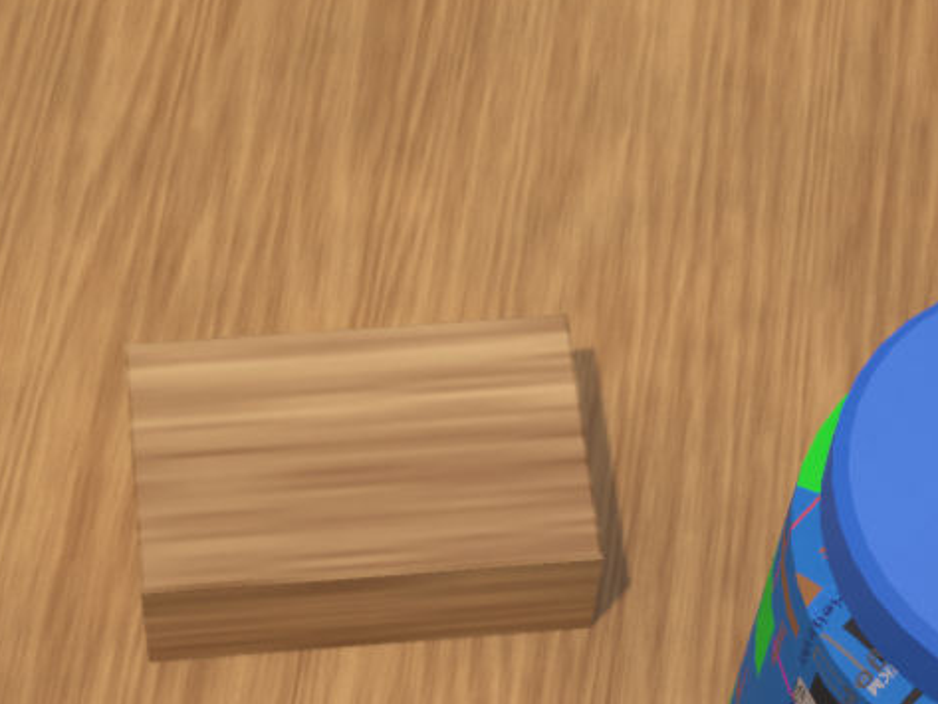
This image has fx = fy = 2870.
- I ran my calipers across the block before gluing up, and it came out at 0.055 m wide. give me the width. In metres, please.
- 0.055 m.
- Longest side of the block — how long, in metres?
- 0.078 m.
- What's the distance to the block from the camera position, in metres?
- 0.49 m.
